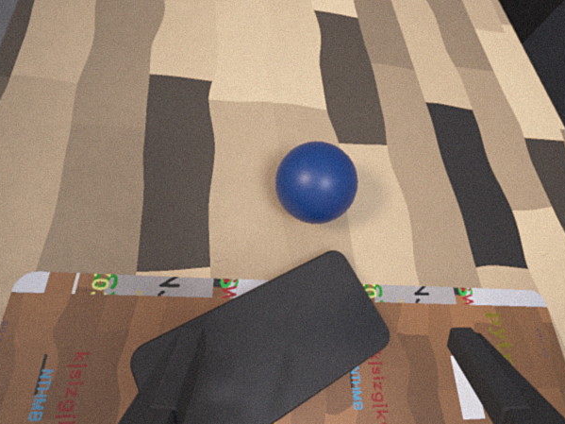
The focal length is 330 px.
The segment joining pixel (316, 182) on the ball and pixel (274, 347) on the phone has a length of 10 cm.
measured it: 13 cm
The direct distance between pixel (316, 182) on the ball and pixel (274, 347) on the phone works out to 13 cm.
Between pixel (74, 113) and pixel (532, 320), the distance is 48 cm.
